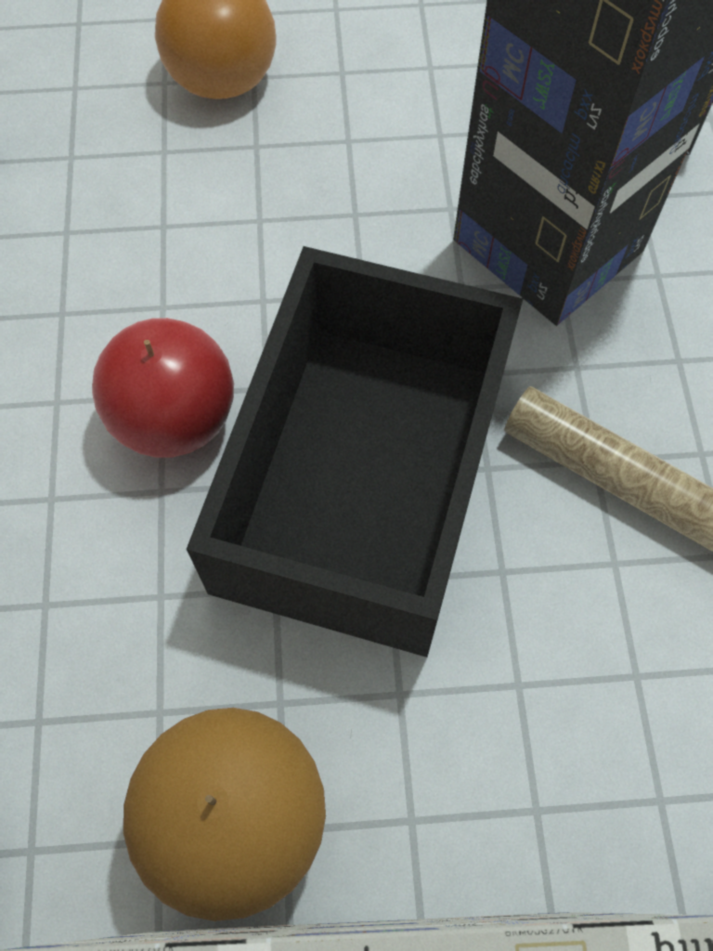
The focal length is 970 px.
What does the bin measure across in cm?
10.3 cm or so.
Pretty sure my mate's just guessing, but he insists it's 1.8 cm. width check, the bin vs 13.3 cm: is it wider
Nope.
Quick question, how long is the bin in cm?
I'd say 16.4 cm.
